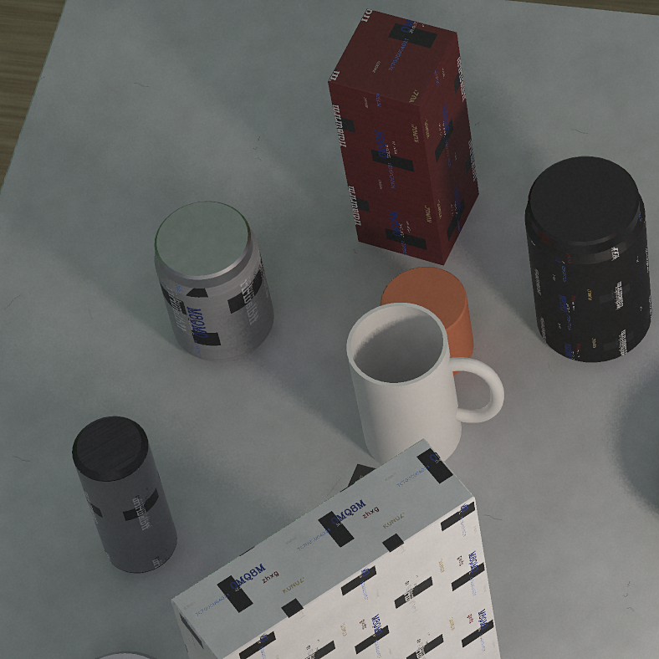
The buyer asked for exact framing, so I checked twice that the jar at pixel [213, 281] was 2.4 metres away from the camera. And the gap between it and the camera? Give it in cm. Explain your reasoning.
Distance ≈ 240.0 cm, as given
Answer: 240.0 cm
